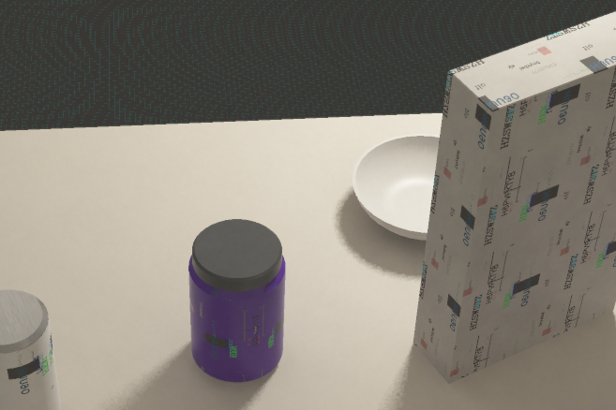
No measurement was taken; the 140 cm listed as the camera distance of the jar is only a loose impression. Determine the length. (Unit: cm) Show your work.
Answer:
Distance from the camera ≈ 117.6 cm
Edges: (237, 219), (237, 381)
Size in pixels = 381 - 219 = 162 px
Focal length ≈ 1440 px
Physical size = distance from the camera × size in pixels / focal length = 117.6 × 162 / 1440 = 13.2 cm
